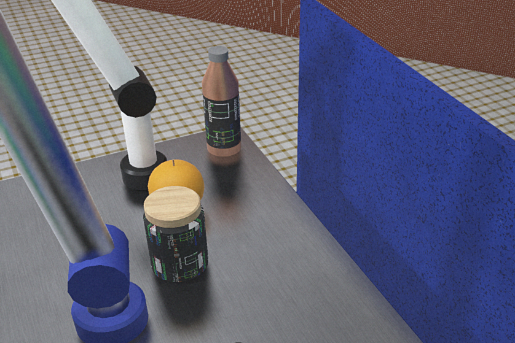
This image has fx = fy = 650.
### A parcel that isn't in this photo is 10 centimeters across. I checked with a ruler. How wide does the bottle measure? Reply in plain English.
I'd put it at 5.4 centimeters.

